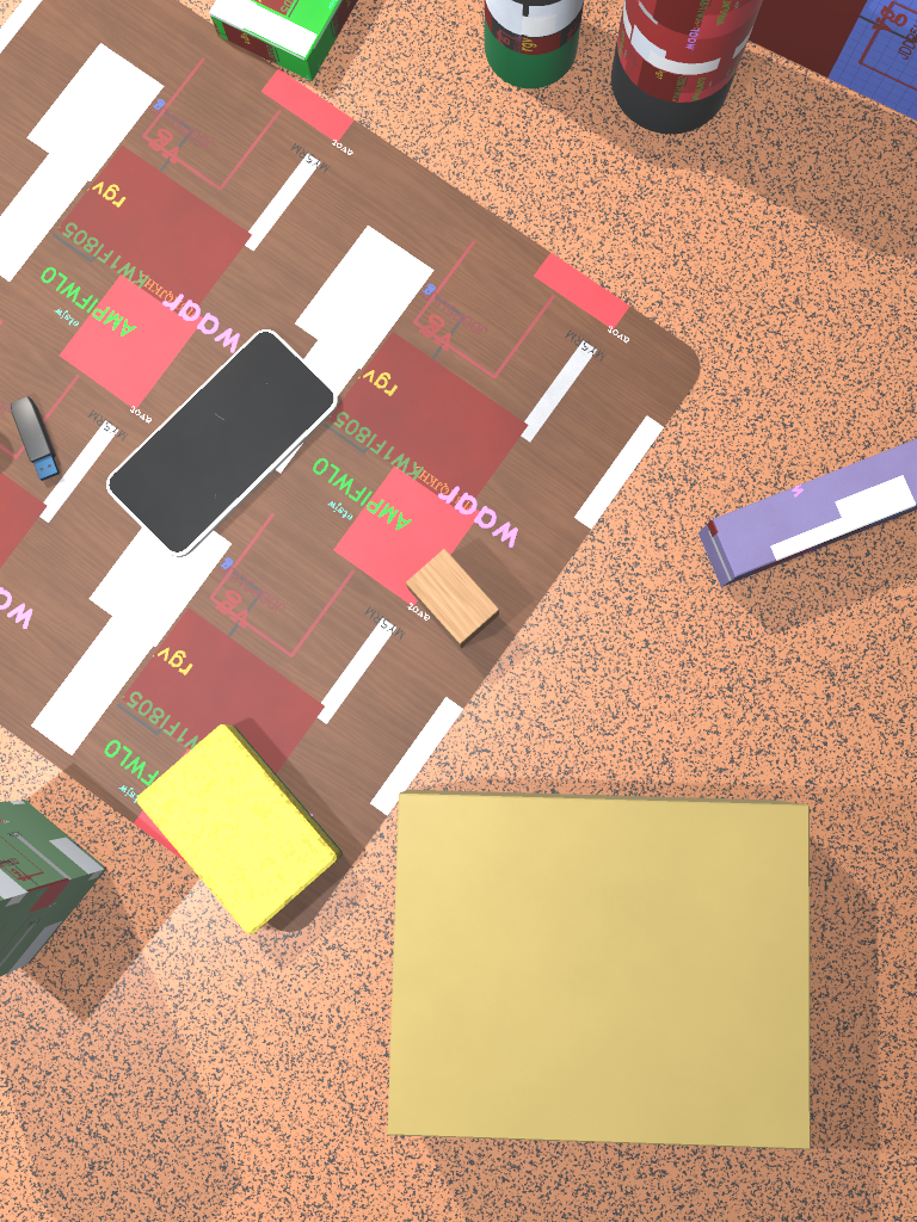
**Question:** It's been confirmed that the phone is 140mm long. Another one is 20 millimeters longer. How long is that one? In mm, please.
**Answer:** 160 millimeters

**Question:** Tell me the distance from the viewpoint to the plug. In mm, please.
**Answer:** ~774 millimeters

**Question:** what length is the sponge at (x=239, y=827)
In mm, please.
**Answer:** ~101 millimeters

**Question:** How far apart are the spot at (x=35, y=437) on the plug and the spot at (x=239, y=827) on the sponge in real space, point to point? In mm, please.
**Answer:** ~268 millimeters

